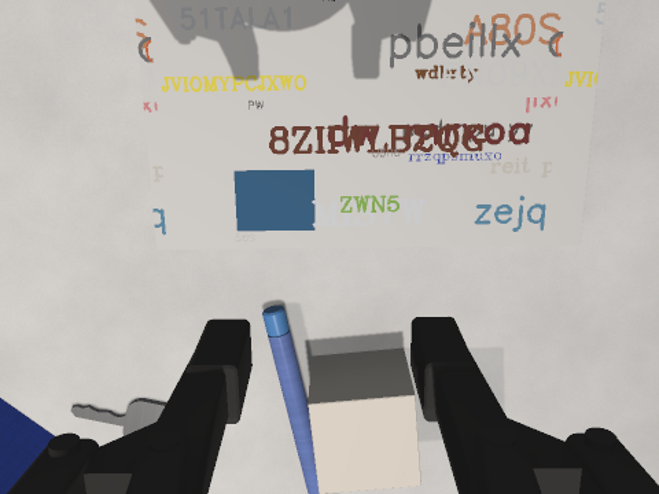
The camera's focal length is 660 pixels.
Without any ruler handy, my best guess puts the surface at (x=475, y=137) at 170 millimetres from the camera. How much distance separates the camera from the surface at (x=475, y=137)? 311 millimetres
